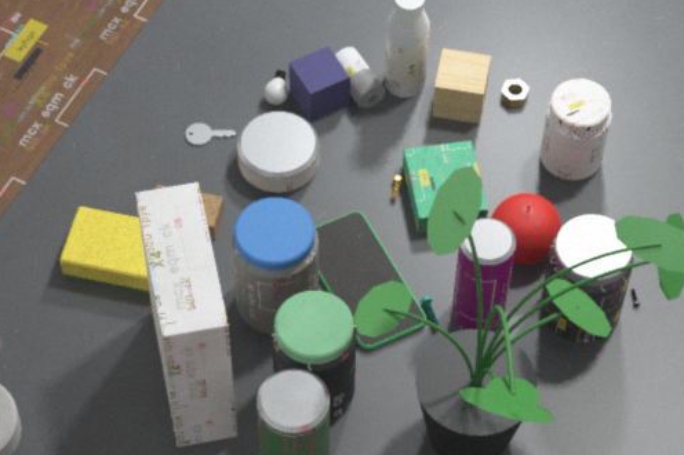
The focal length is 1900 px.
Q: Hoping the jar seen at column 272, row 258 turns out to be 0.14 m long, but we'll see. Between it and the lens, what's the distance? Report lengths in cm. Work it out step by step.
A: Actual size ≈ 12.0 cm
Opposite edges: (275, 197), (275, 319)
Size in pixels = 319 - 197 = 122 px
Depth = focal length · actual size / size in pixels = 1900 · 12.0 / 122 = 186.9 cm
